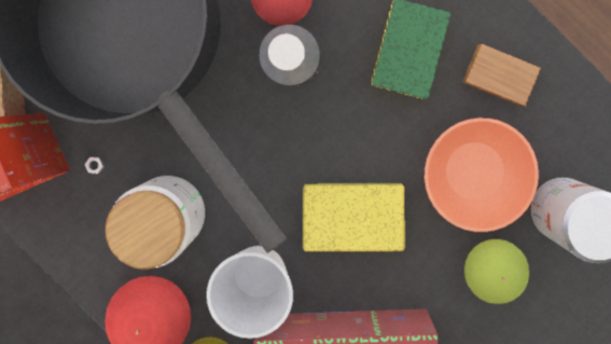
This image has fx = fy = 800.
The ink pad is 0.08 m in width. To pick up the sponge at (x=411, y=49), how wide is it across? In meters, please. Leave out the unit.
0.06
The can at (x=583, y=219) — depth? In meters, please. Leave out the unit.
0.72
